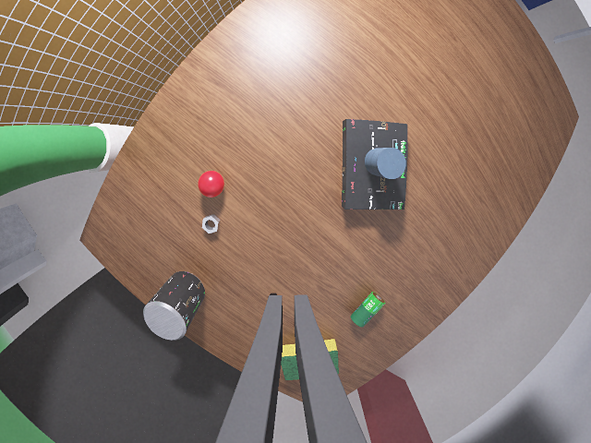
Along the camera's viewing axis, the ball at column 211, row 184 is 332mm out.
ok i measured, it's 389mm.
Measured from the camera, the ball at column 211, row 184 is 389mm away.
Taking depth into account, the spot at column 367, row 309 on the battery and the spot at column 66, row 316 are 877mm apart.
